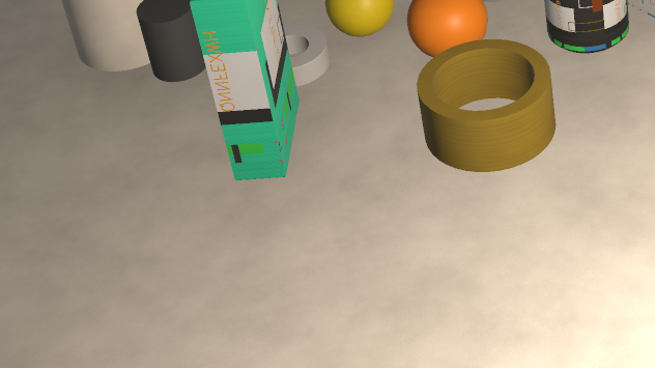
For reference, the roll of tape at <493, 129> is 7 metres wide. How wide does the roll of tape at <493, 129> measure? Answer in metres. That 7 metres doesn't fit this picture. I'd estimate 0.1 metres.
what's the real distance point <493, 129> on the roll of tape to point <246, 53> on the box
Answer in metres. Close to 0.18 metres.
